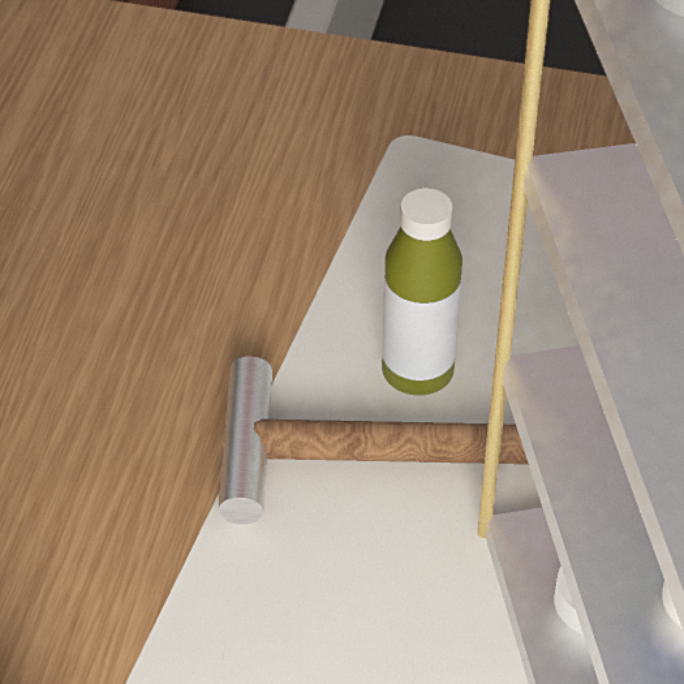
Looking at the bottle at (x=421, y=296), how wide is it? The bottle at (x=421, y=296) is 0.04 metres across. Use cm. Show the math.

Real size = 4.0 cm (from the question)
Answer: 4.0 cm
